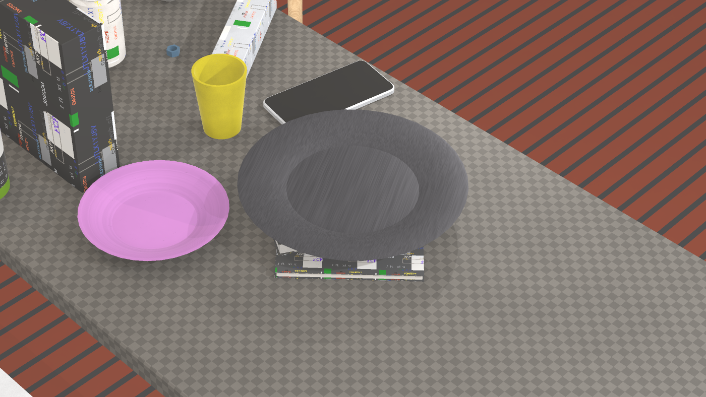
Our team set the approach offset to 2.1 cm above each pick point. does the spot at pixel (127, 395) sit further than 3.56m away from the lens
nope
